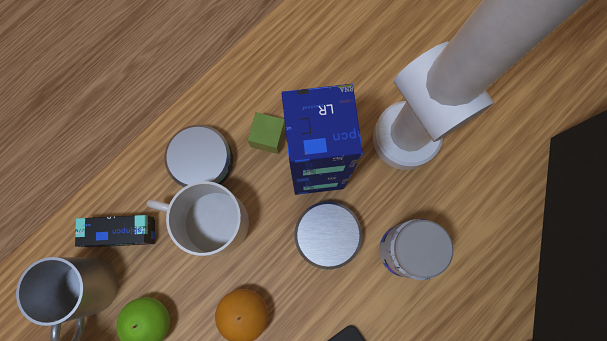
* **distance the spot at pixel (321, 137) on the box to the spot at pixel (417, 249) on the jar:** 18.3 cm
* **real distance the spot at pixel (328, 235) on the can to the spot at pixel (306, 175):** 12.5 cm
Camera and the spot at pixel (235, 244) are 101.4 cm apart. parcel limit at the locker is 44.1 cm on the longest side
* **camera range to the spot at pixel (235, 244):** 101.4 cm
